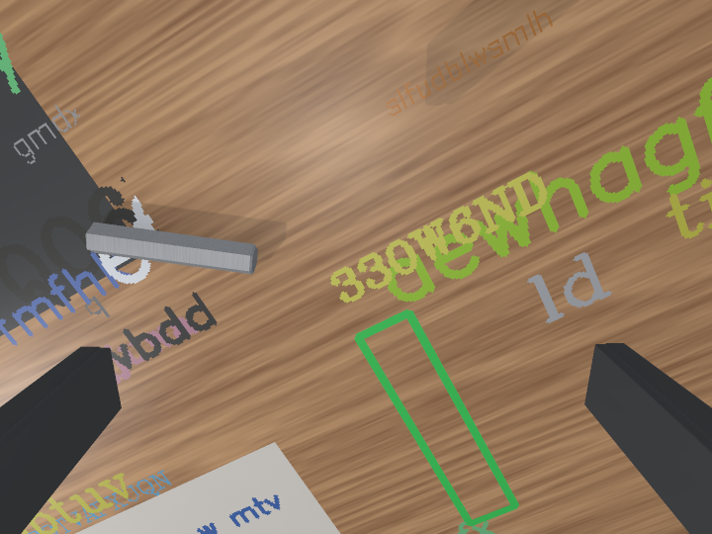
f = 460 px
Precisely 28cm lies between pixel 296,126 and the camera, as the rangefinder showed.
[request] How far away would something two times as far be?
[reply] 56cm.
